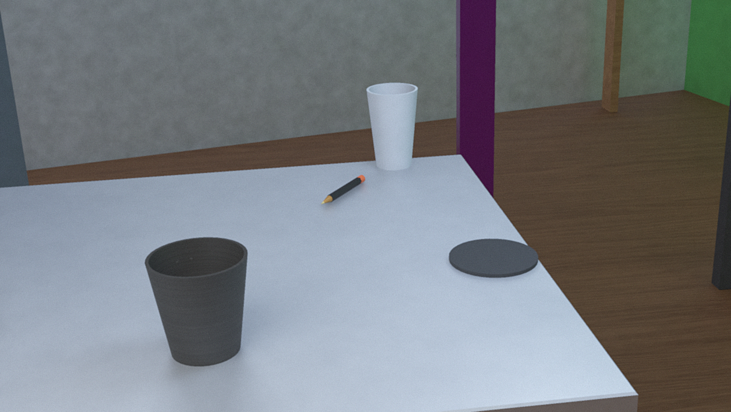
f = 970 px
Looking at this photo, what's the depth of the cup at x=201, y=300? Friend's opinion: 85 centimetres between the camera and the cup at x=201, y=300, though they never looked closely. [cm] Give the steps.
Physical span ≈ 7.3 cm
Edge pixels: (159, 313), (245, 288)
Apparent span = √((245 - 159)² + (313 - 288)²) = 90 px
Distance from the camera = focal length · physical span / apparent span = 970 · 7.3 / 90 = 78.7 cm
